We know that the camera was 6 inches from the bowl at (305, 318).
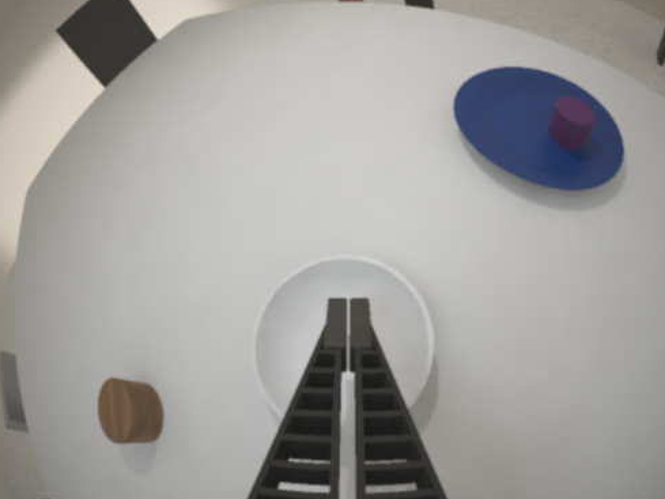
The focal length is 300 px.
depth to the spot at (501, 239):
6 inches
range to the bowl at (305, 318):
6 inches
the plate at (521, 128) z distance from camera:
6 inches
